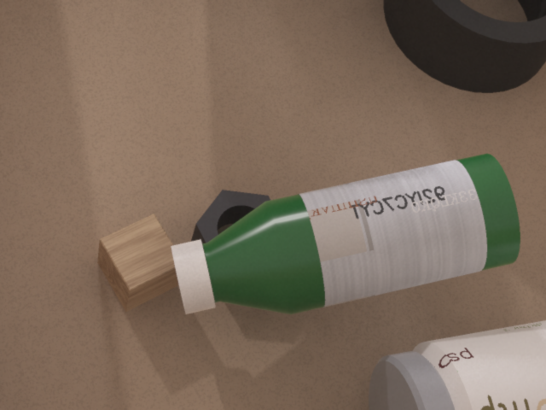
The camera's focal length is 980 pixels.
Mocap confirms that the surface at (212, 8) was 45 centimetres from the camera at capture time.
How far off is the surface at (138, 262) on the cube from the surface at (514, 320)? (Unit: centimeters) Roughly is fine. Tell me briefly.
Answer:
It comes to 16 centimetres.
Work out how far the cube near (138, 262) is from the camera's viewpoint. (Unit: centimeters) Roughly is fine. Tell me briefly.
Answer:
The camera is 36 centimetres from the cube near (138, 262).
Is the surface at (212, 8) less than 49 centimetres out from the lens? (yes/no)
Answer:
Yes
